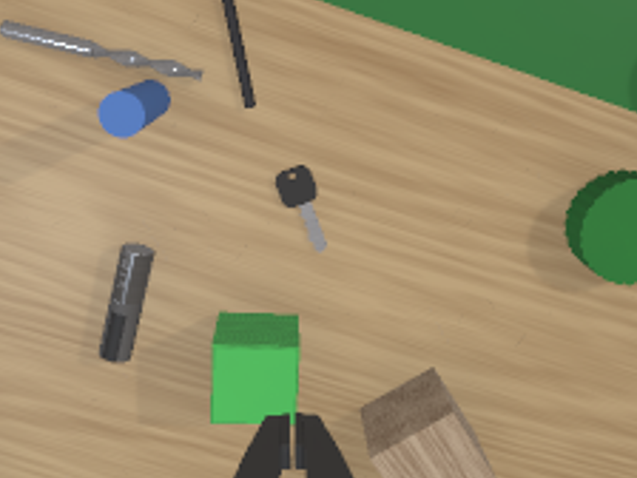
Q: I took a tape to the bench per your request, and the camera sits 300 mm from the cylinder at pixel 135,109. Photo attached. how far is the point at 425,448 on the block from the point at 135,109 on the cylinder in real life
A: ~230 mm
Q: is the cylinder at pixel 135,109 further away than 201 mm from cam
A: Yep
